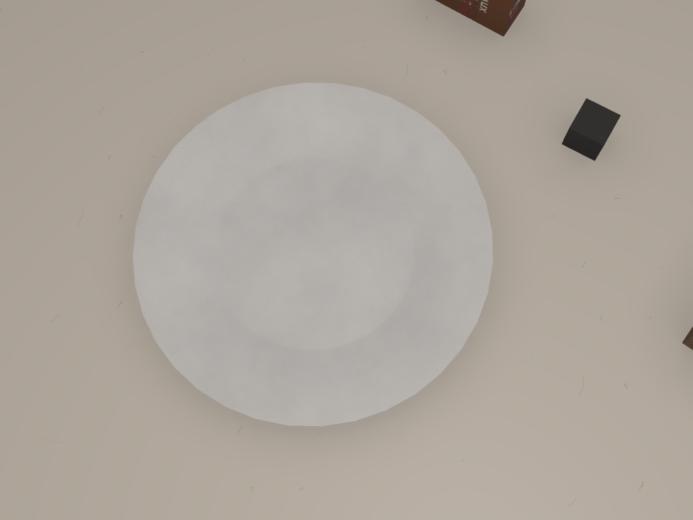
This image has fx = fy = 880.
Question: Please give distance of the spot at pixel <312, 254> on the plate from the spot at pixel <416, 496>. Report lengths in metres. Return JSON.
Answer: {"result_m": 0.16}

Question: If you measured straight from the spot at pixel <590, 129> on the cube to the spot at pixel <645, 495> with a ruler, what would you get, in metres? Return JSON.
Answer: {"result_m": 0.223}

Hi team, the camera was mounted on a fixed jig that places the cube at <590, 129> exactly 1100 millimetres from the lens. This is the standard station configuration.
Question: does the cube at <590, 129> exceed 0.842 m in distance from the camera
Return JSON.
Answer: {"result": true}

